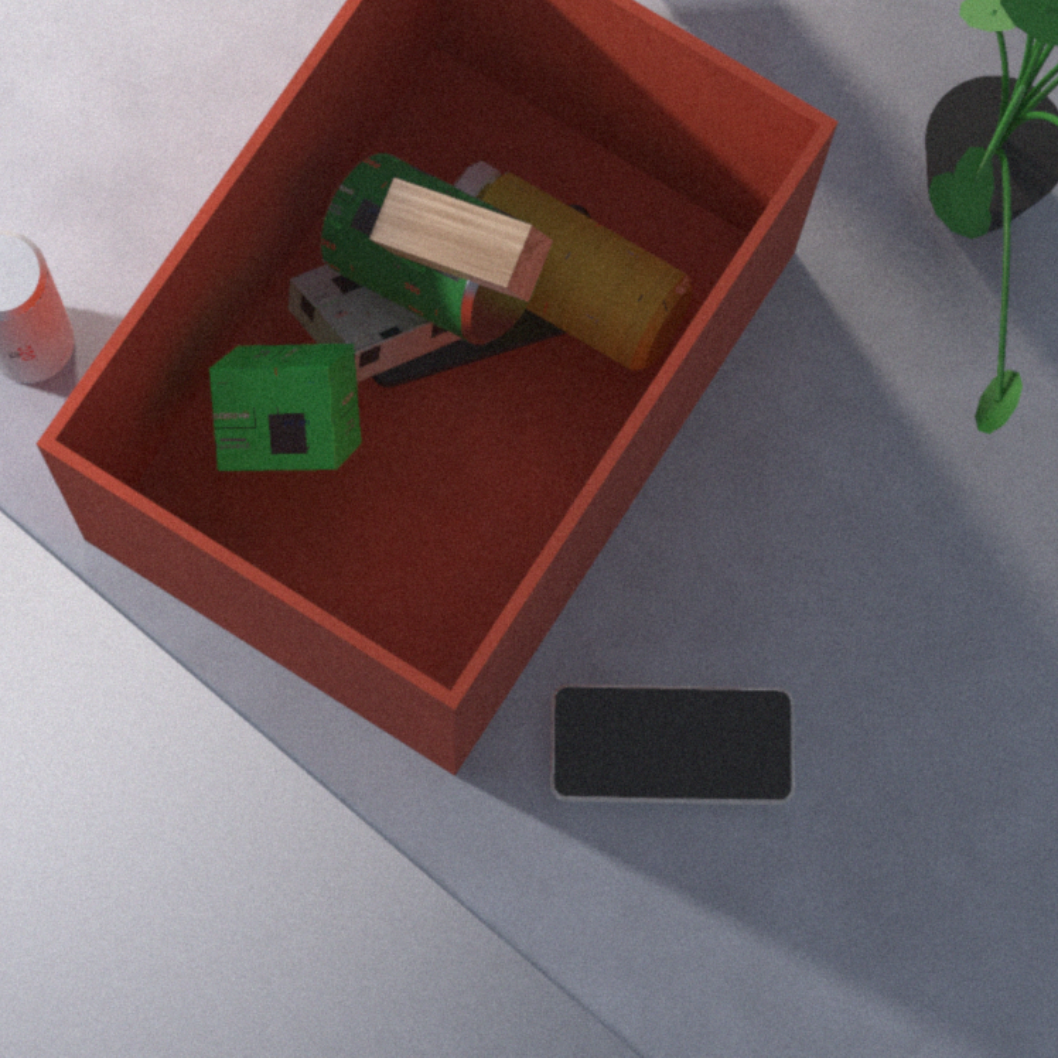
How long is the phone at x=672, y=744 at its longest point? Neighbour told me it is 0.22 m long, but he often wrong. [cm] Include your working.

Distance from the camera ≈ 180.3 cm
Endpoints: (550, 742), (793, 746)
Span in pixels = sqrt((793 - 550)^2 + (746 - 742)^2) = 243 px
Focal length ≈ 3110 px
Physical span = distance from the camera * span in pixels / focal length = 180.3 * 243 / 3110 = 14.1 cm
